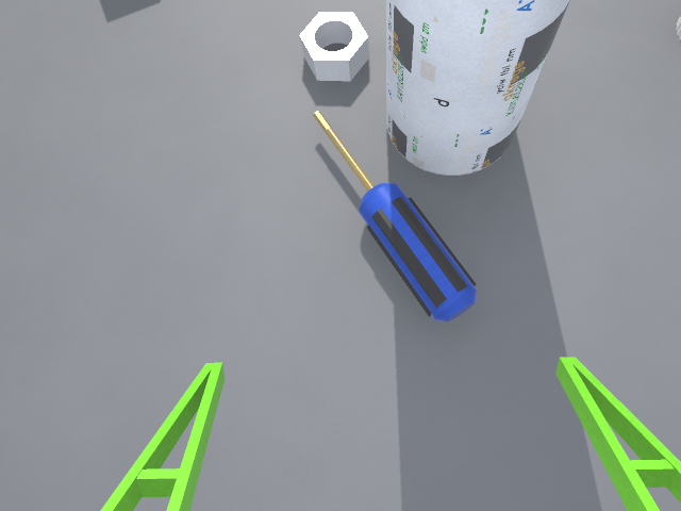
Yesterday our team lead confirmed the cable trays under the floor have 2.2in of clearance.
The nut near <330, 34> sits 9.3in from the camera.
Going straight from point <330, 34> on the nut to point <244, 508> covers 7.6in.
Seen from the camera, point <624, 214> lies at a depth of 8in.
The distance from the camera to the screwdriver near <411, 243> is 7.4in.
